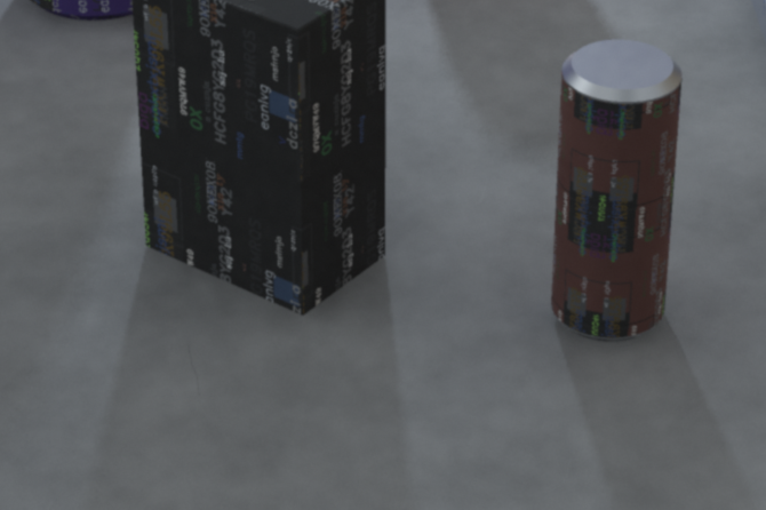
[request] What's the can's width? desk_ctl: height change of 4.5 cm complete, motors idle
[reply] Approximately 5.2 cm.
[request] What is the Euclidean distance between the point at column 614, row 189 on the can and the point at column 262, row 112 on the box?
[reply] I get 16.2 cm.
